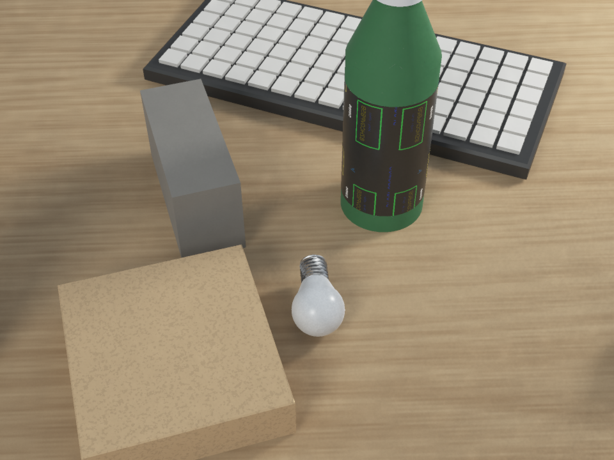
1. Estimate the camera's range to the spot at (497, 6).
Looks like 0.755 m.
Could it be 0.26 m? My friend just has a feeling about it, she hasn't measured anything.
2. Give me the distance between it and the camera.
Estimated at 0.755 m.
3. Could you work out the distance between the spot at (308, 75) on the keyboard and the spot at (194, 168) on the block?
It comes to 0.167 m.
